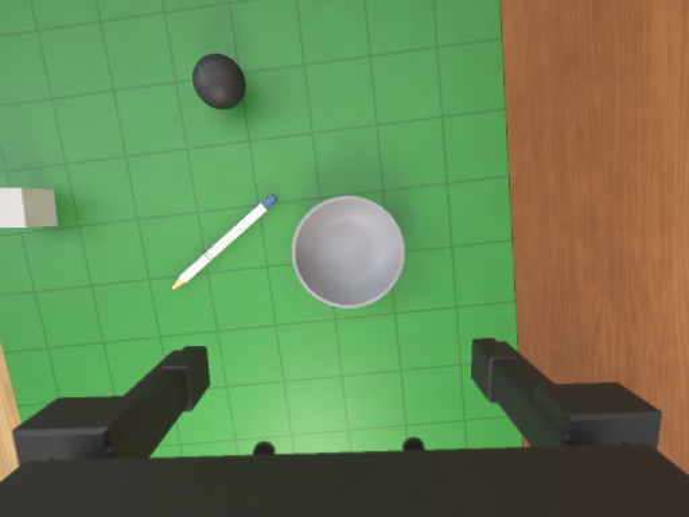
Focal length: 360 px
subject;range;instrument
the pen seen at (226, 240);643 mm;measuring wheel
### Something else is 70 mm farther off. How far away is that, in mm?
713 mm.

